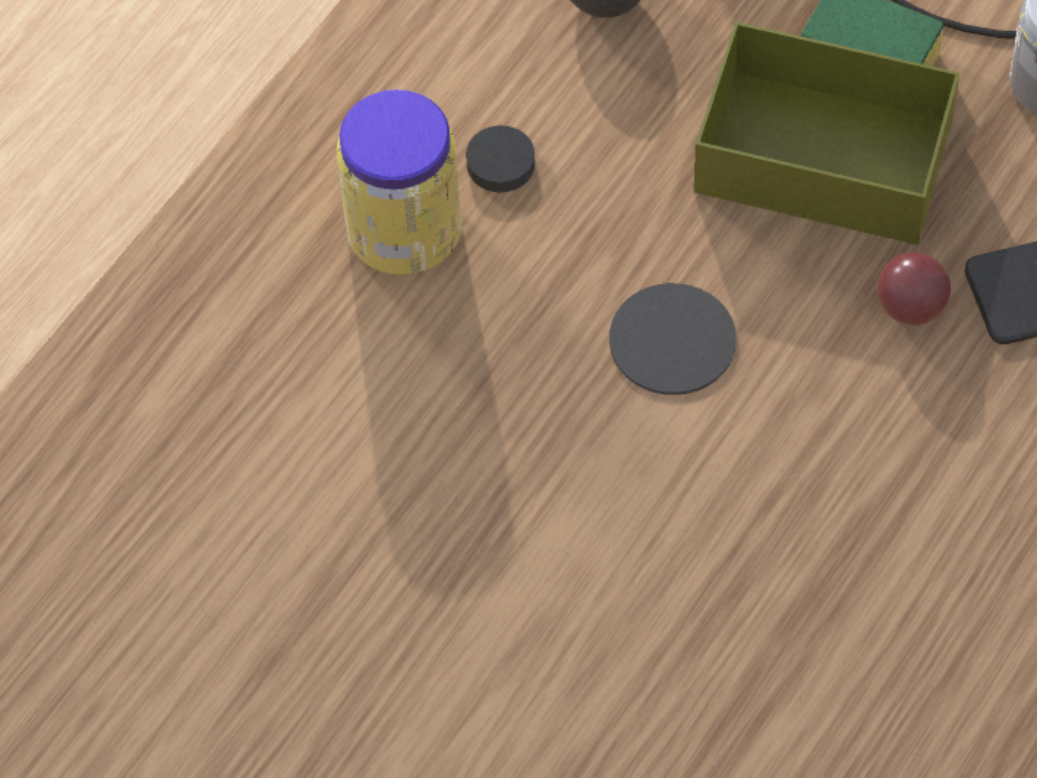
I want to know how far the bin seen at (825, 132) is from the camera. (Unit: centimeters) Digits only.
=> 236
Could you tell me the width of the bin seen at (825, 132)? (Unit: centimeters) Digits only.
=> 17
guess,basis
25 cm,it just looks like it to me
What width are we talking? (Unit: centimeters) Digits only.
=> 17
